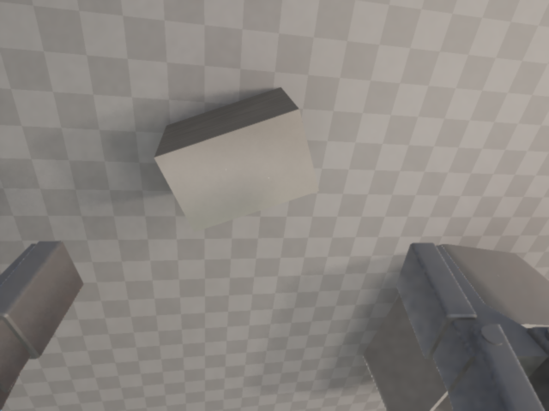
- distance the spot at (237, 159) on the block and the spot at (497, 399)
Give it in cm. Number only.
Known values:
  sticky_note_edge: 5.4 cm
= 11.9
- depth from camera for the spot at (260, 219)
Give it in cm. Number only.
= 22.1
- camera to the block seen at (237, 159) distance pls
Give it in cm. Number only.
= 14.8
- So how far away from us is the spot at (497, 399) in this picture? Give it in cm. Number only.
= 6.4
